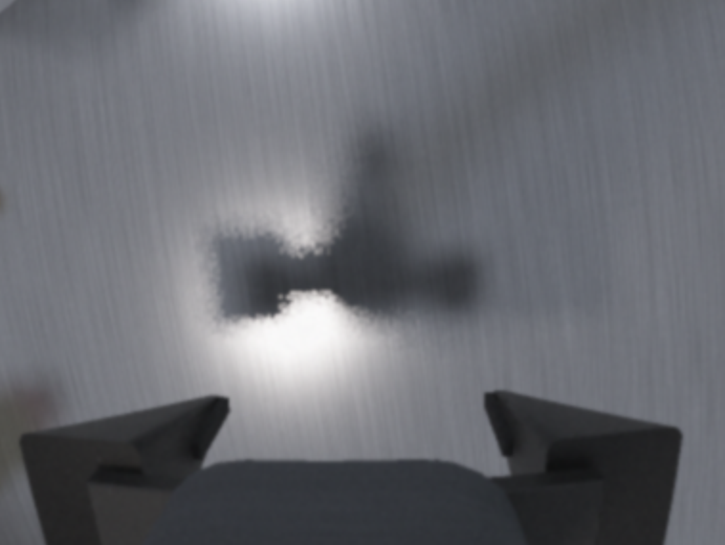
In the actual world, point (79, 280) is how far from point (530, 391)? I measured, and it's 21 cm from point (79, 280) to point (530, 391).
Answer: 21 cm
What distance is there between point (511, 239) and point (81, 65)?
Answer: around 20.4 cm
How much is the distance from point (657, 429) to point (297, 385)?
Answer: around 17.4 cm
